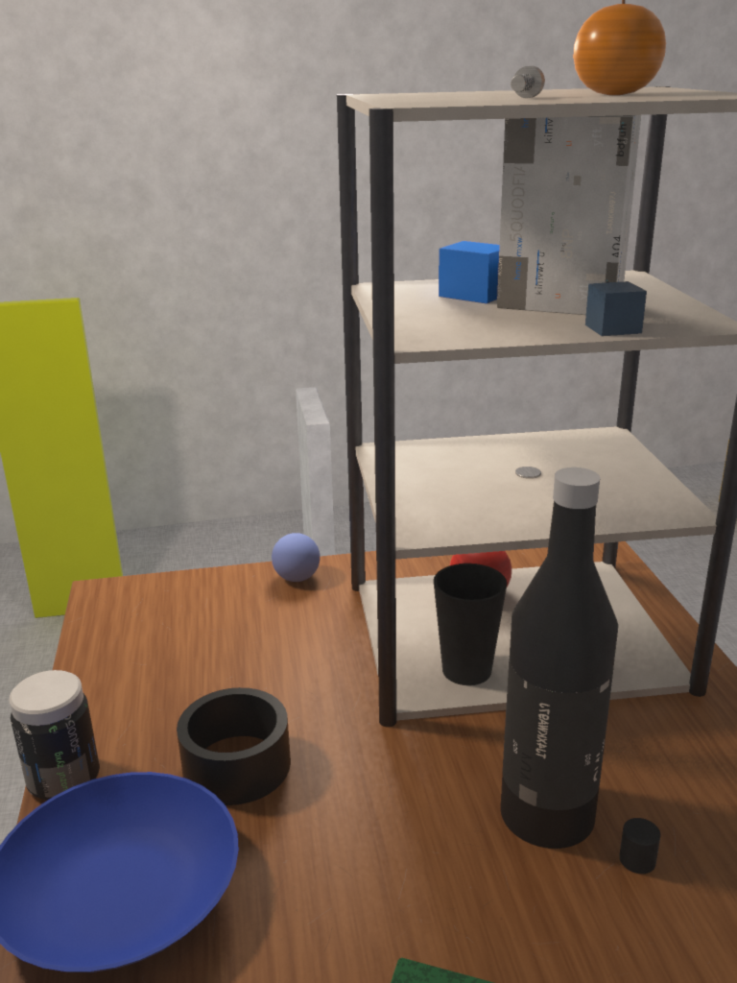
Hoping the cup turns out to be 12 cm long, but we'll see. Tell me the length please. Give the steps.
Depth ≈ 88.3 cm
Opposite edges: (469, 563), (469, 684)
Size in pixels = 684 - 563 = 121 px
Focal length ≈ 920 px
True size = depth · size in pixels / focal length = 88.3 · 121 / 920 = 11.6 cm
